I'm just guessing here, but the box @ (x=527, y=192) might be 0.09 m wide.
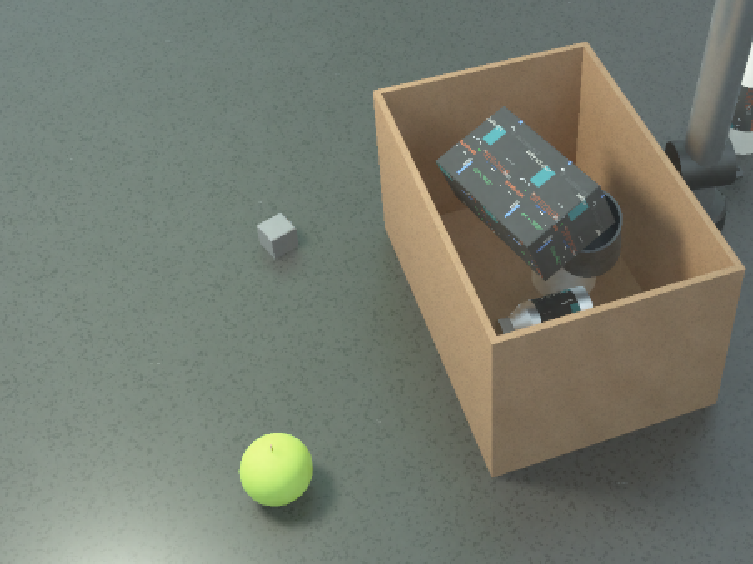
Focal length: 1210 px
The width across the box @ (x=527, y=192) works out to 0.11 m.
